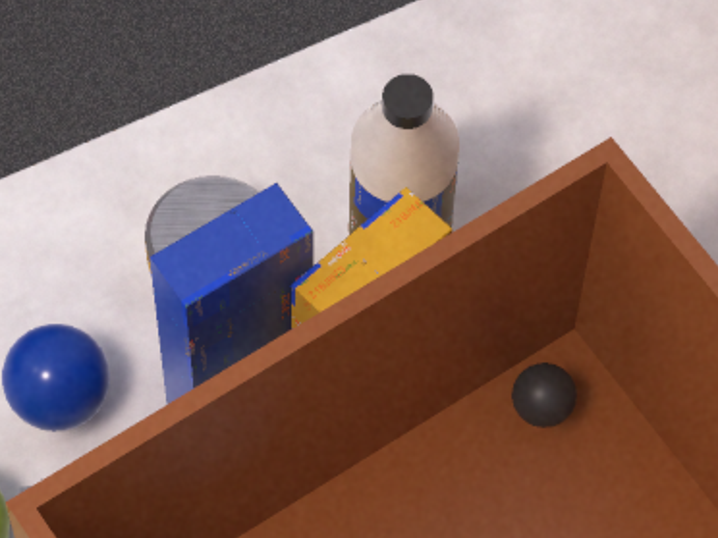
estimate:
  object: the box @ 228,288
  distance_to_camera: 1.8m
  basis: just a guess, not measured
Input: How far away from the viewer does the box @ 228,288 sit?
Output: Approx. 1.56m
